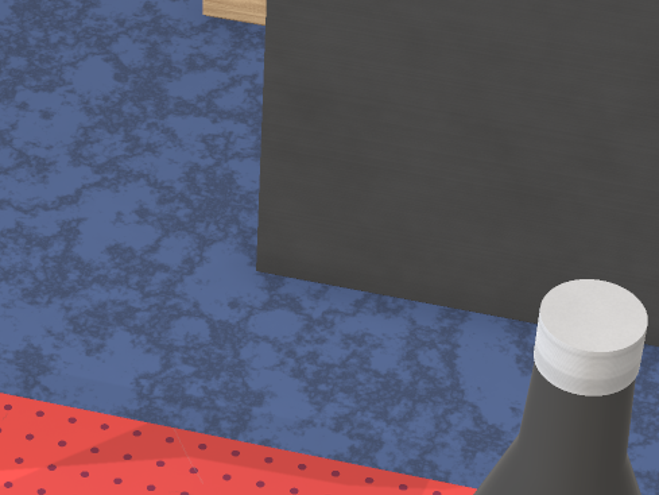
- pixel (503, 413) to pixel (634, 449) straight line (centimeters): 12
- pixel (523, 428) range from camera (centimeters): 72.5
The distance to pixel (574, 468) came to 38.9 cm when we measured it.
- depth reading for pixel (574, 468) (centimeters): 38.9
